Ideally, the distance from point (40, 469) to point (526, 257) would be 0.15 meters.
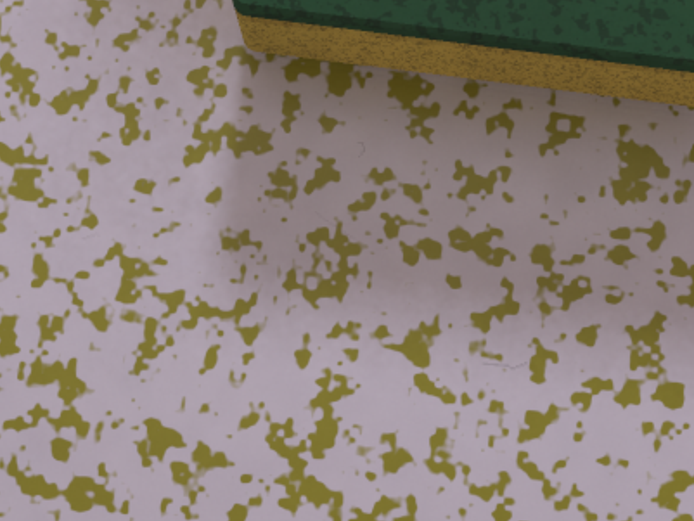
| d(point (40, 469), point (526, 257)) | 0.121 meters |
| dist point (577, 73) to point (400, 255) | 0.059 meters |
